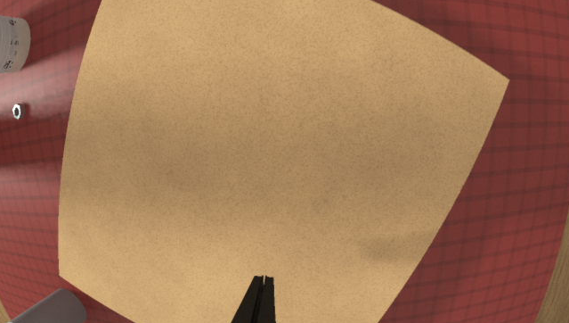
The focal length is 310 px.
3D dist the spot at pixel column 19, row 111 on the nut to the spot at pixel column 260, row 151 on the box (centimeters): 24.9
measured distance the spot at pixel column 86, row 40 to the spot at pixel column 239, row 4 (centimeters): 15.3
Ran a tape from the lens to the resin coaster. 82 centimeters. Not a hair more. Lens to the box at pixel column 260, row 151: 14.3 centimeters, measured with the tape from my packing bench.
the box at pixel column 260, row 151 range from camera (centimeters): 14.3
